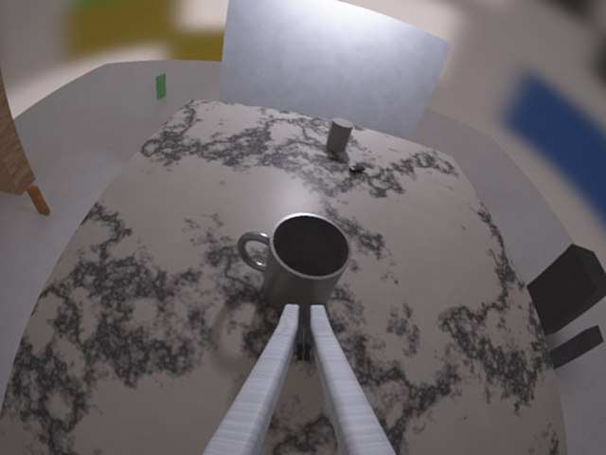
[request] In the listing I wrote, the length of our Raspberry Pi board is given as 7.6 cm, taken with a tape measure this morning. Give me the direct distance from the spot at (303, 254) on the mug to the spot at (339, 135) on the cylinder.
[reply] 33.2 cm.
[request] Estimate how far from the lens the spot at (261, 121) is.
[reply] 61.9 cm.
